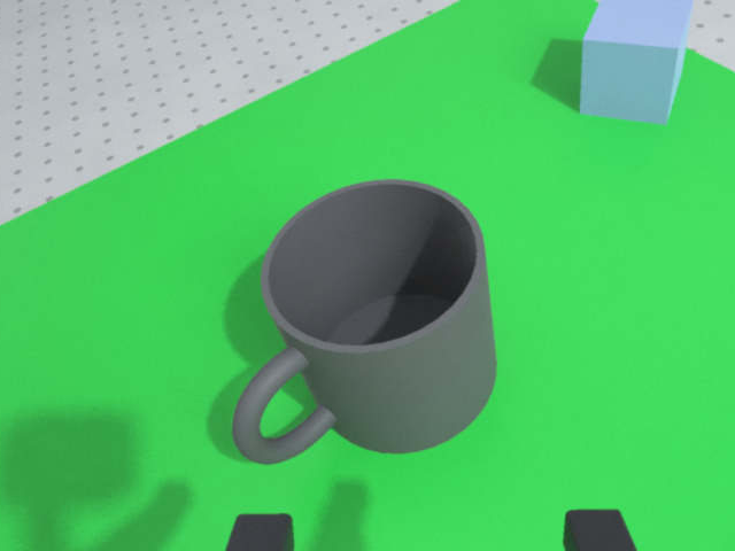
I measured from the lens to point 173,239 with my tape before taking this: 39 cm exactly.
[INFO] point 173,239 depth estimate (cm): 39
